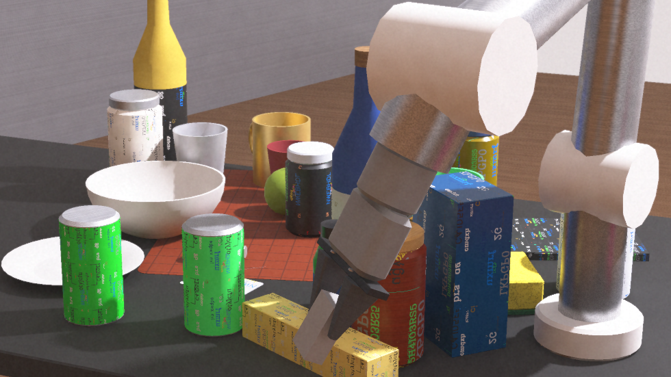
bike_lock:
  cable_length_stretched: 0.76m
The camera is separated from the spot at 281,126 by 2m.
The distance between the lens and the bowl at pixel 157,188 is 1.8m.
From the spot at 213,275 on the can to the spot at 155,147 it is 0.5m.
